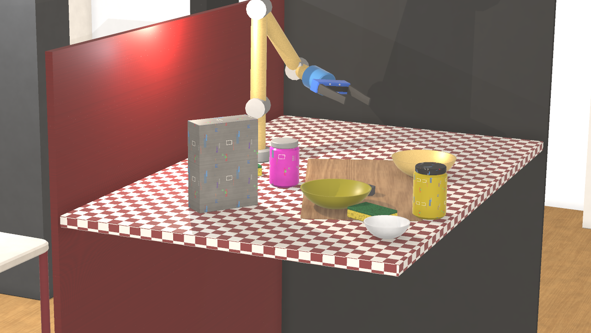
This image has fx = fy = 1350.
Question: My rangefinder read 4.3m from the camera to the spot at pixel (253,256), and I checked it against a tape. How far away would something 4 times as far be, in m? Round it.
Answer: 17.2m

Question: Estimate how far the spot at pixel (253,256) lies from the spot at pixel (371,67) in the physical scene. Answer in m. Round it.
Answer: 0.7m

